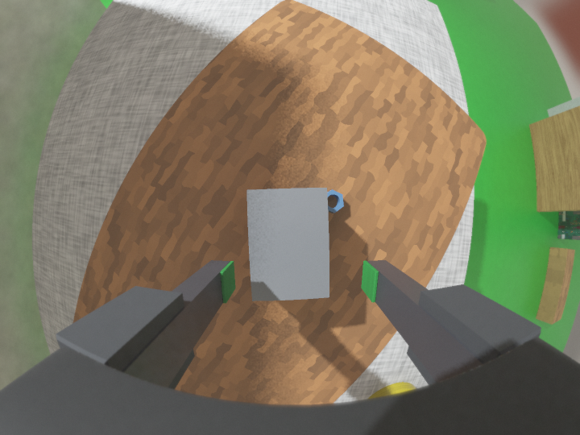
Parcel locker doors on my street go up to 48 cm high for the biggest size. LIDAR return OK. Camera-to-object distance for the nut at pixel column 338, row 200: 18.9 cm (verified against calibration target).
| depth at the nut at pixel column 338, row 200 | 18.9 cm |
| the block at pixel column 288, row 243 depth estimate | 14.7 cm |
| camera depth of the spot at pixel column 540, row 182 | 87.2 cm |
